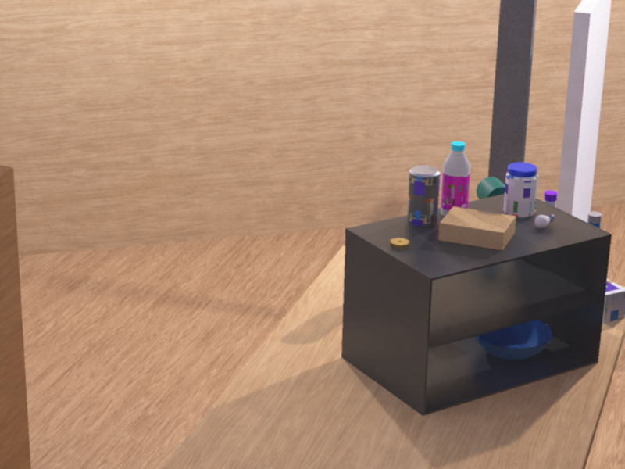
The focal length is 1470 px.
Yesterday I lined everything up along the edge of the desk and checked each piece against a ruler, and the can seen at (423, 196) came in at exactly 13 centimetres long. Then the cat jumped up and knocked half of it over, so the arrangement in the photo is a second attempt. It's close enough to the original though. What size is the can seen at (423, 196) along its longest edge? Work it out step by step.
Physical size = 13.0 cm, as given
So the length is 13.0 cm.
